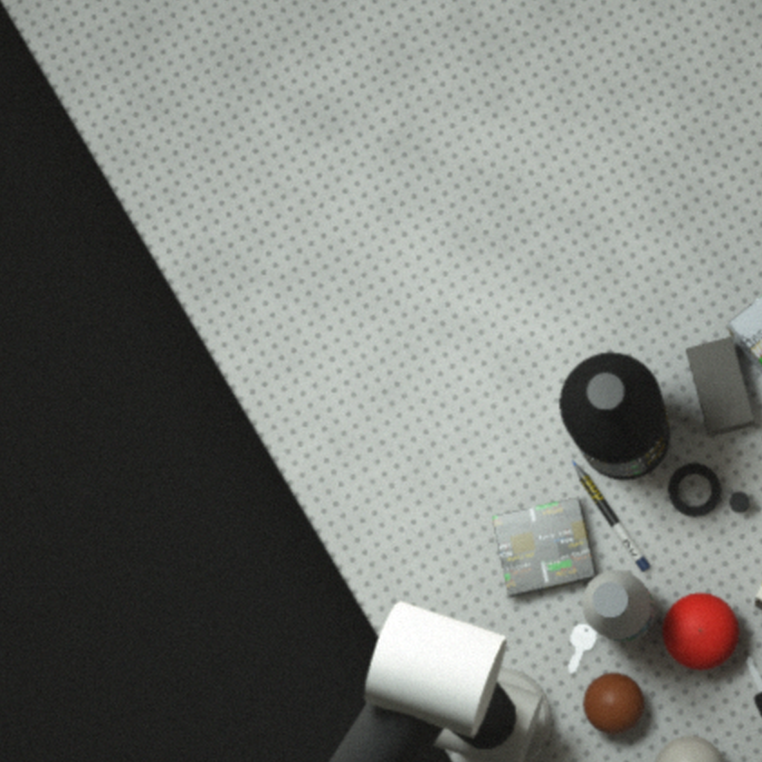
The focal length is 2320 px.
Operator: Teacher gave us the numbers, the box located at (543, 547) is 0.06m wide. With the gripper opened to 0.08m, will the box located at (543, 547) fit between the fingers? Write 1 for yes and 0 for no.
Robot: 1
